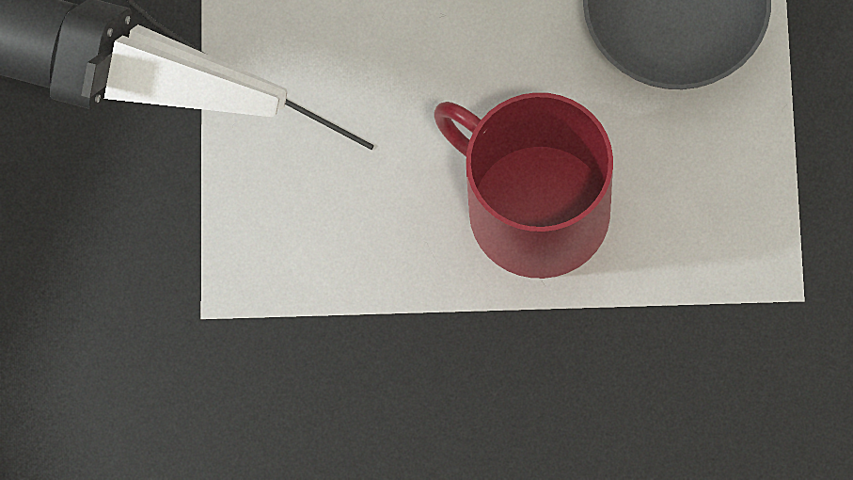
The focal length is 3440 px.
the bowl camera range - 2.2 m.
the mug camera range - 2.2 m.
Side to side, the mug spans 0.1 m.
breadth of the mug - 0.1 m.
